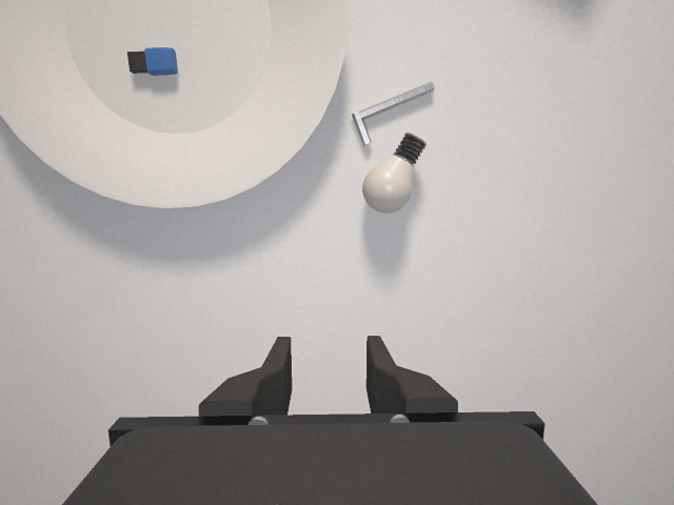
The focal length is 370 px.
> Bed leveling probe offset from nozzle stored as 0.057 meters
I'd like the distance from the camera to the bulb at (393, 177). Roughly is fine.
Approximately 0.23 meters
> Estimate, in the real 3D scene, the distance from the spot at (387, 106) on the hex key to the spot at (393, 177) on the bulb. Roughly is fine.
Approximately 0.05 meters
